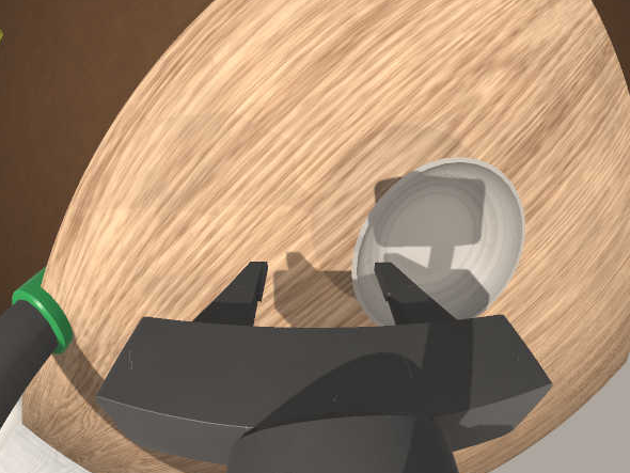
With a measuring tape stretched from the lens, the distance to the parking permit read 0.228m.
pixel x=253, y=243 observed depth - 0.19m
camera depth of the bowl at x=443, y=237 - 0.191m
